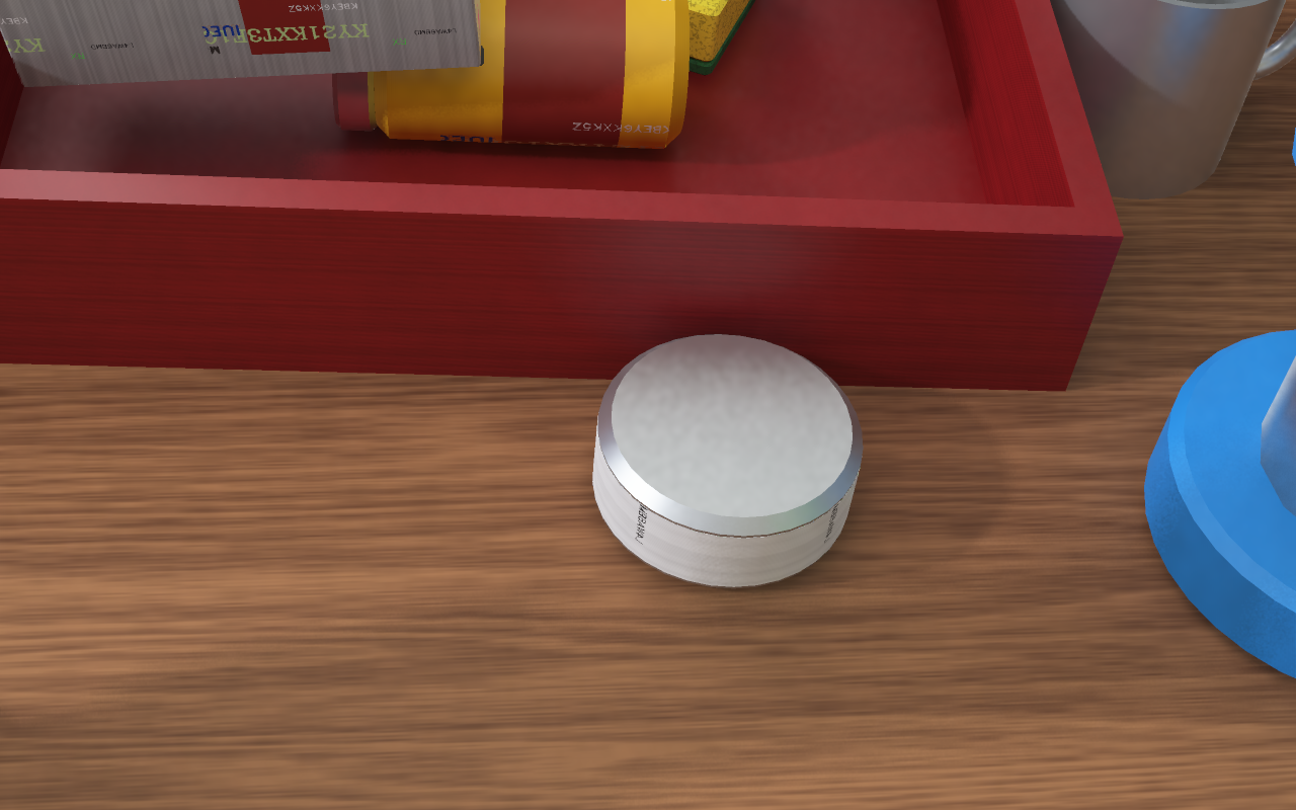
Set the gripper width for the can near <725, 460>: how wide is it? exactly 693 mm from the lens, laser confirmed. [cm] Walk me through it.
Distance from the camera = 69.3 cm (your figure)
Endpoints: (597, 435), (854, 487)
Span in pixels = √((854 - 597)² + (487 - 435)²) = 262 px
Focal length ≈ 1820 px
True span = distance from the camera × span in pixels / focal length = 69.3 × 262 / 1820 = 10.0 cm
